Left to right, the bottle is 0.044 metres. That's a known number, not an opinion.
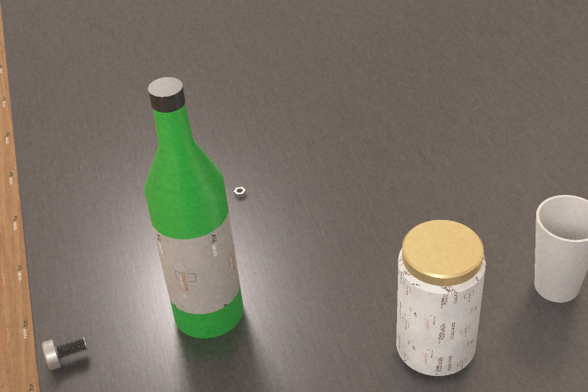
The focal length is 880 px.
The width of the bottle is 0.044 metres.
